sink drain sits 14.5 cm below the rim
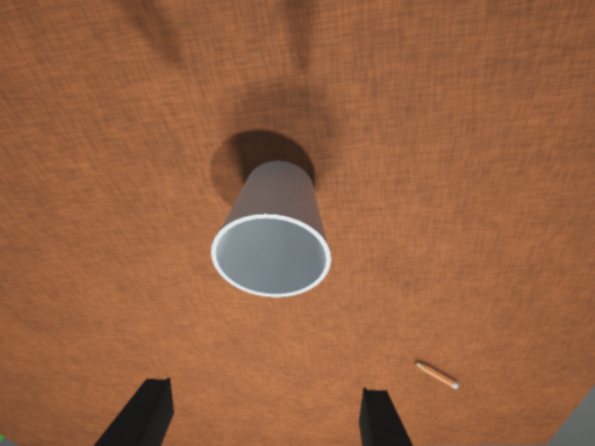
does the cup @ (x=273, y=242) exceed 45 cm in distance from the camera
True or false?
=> False.
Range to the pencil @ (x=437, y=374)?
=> 55.4 cm.
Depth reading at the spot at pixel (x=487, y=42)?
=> 25.9 cm.
